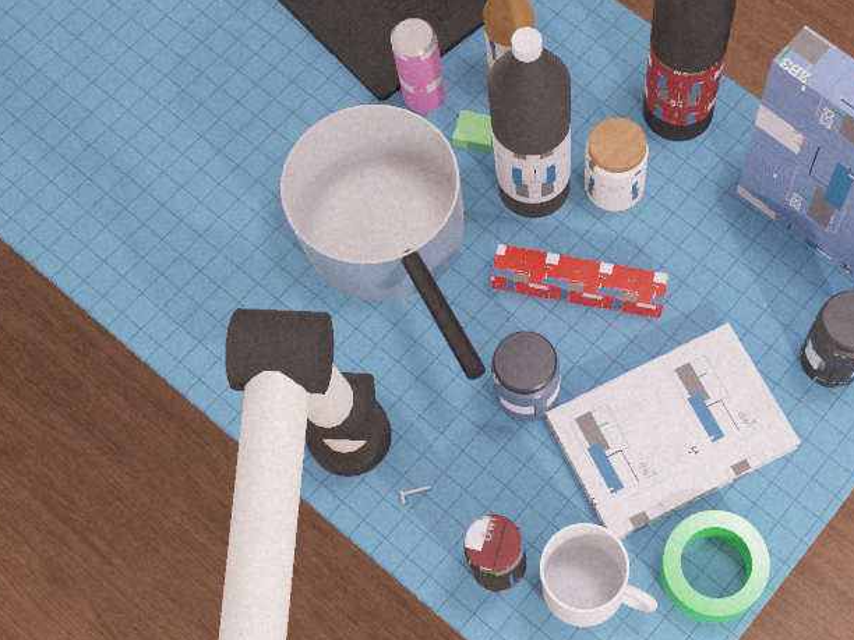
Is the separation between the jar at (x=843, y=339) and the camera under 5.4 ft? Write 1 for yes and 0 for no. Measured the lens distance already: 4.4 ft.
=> 1
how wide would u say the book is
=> approx. 0.5 ft
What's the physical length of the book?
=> approx. 0.8 ft
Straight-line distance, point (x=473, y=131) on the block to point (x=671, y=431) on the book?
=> approx. 1.5 ft
